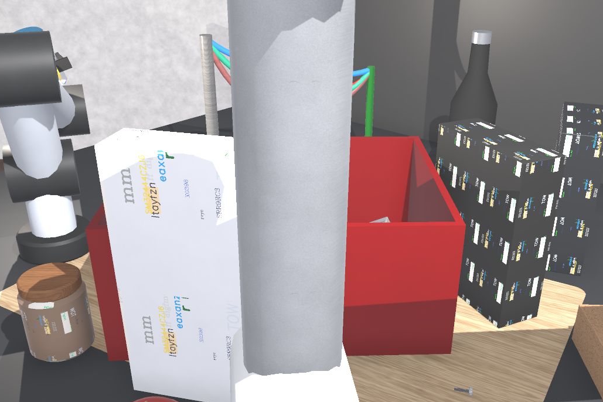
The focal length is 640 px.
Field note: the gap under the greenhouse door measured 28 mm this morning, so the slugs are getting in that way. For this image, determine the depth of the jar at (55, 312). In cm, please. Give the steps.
Actual size: about 11.2 cm
Opposite edges: (44, 264), (67, 359)
Size in the image = sqrt((67 - 44)^2 + (359 - 264)^2) = 98 px
Distance = focal length * actual size / size in the image = 640 * 11.2 / 98 = 73.1 cm
